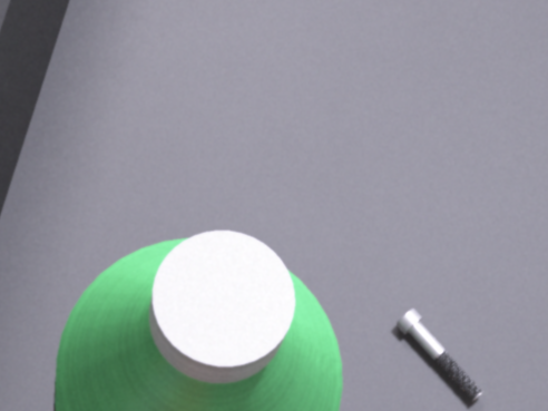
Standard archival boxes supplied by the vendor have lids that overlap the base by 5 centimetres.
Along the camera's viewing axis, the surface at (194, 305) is 39 centimetres out.
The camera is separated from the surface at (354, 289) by 59 centimetres.
